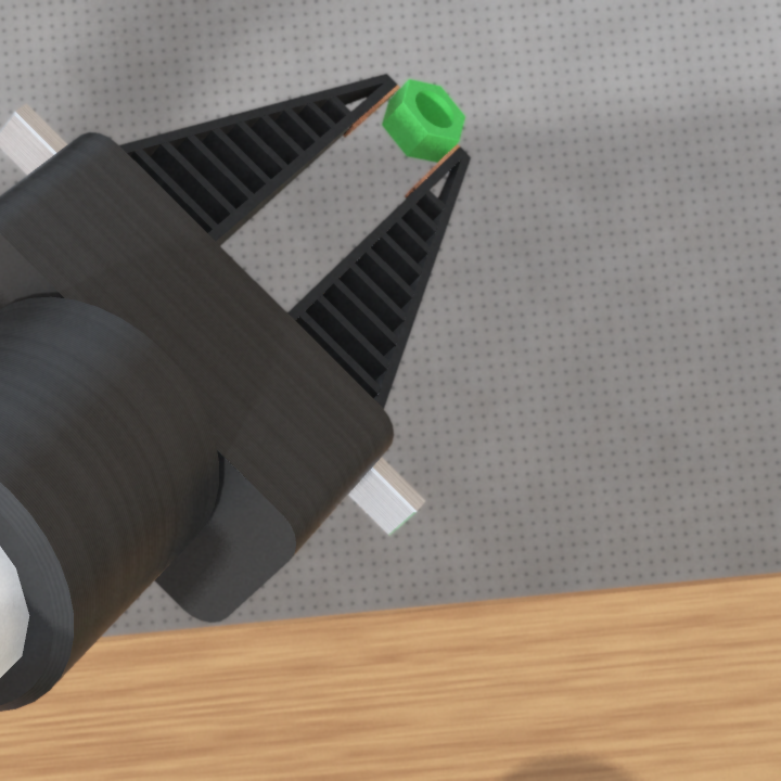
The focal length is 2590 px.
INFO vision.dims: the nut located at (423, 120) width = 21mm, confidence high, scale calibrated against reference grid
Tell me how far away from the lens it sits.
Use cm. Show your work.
Actual size = 2.1 cm (your figure)
Endpoints: (397, 92), (450, 150)
Size in the image = sqrt((450 - 397)^2 + (150 - 92)^2) = 79 px
Distance = focal length * actual size / size in the image = 2590 * 2.1 / 79 = 68.8 cm
